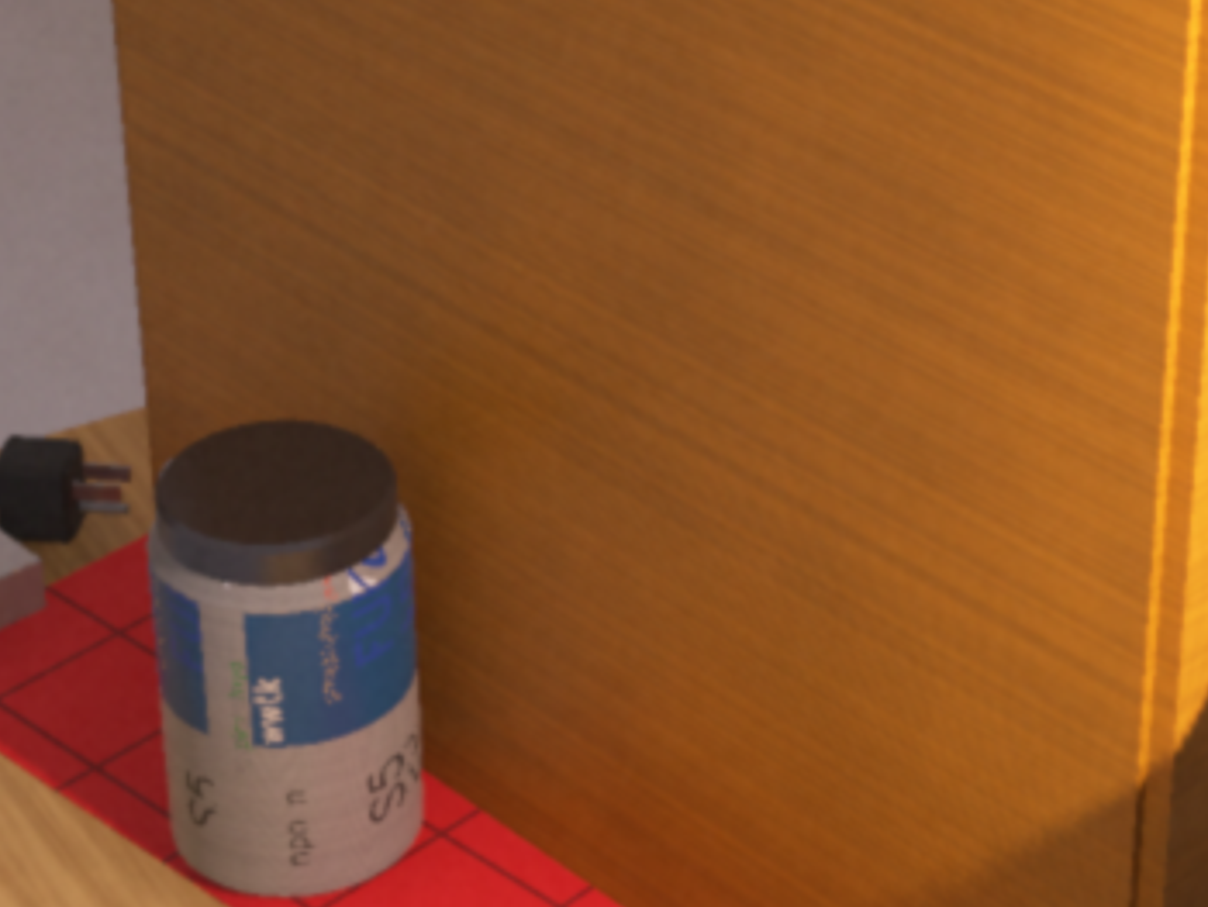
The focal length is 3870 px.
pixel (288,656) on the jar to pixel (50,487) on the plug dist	236 mm
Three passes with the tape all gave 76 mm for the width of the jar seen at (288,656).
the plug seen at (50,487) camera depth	1323 mm
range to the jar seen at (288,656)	1120 mm
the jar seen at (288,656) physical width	76 mm
